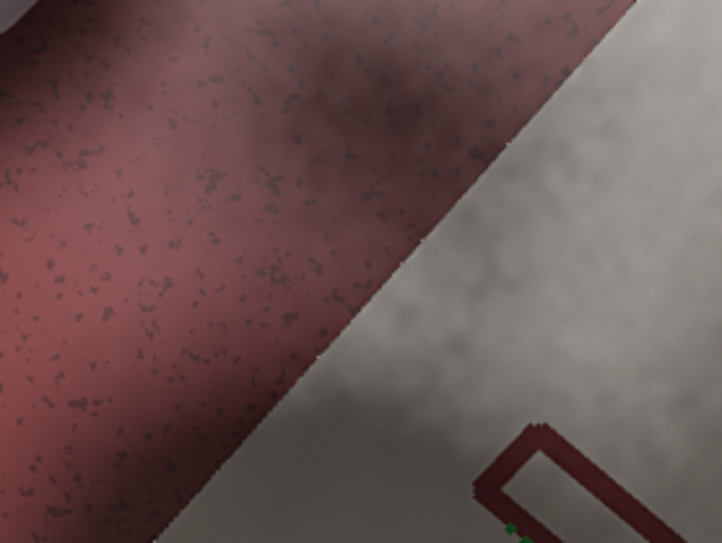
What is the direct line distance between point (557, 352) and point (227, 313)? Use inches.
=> 1.6
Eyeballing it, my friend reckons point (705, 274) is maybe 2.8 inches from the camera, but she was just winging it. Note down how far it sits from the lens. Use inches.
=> 5.9
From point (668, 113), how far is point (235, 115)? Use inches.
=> 2
